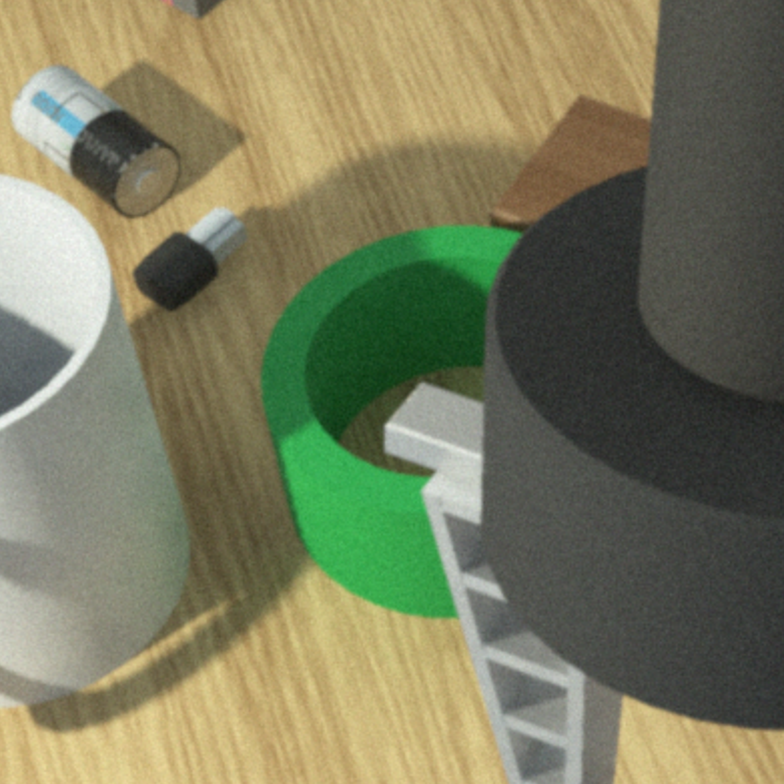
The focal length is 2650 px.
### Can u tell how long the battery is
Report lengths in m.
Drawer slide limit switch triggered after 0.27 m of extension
0.055

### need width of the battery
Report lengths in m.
0.025

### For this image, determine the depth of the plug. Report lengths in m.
0.781

